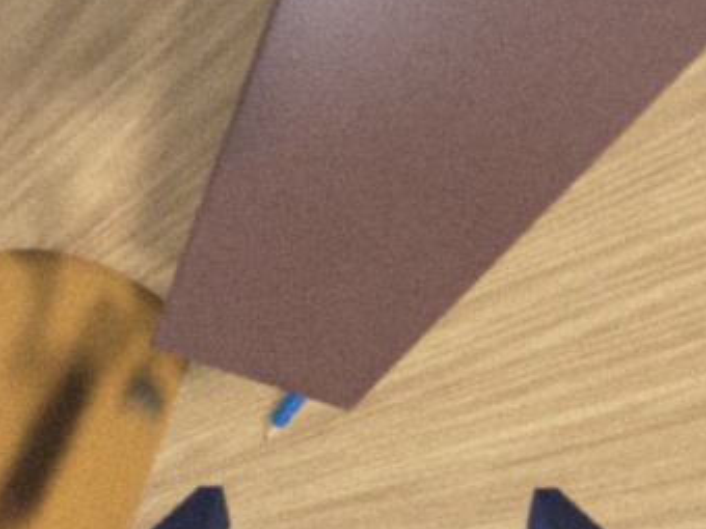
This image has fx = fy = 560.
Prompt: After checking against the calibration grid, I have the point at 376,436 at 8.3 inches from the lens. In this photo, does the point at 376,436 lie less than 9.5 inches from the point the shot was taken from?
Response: yes

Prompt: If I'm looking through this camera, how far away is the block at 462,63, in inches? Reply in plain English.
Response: The depth is 2.2 inches.

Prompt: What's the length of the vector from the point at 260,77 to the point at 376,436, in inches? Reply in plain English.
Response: 6.9 inches

